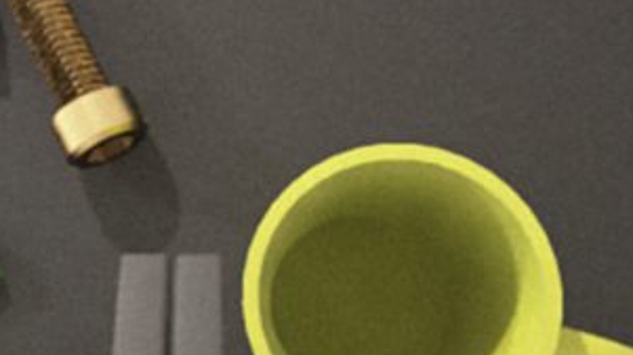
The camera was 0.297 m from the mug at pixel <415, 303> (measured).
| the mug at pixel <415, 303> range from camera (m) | 0.297 |
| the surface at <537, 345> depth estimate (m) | 0.186 |
